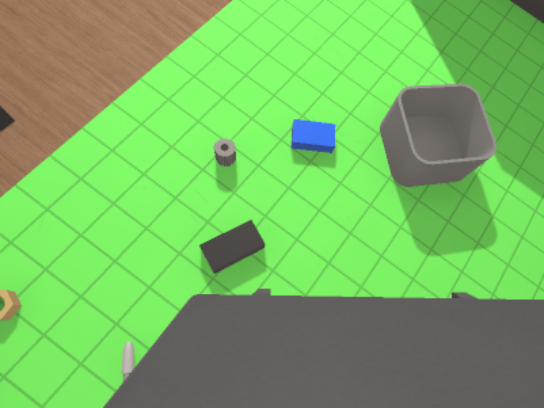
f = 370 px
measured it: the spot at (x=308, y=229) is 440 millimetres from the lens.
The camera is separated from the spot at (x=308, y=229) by 440 millimetres.
